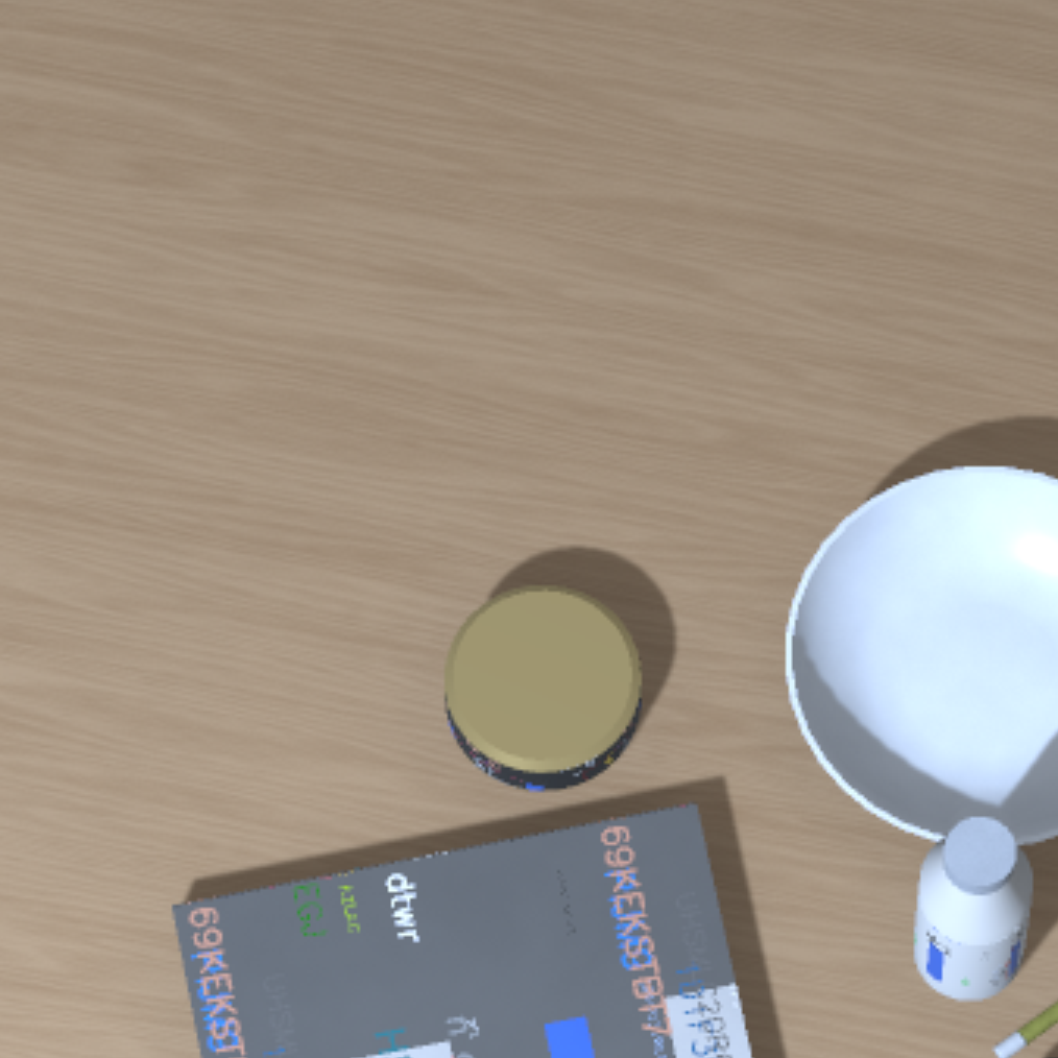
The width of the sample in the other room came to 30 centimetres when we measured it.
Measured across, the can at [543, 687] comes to 8 centimetres.
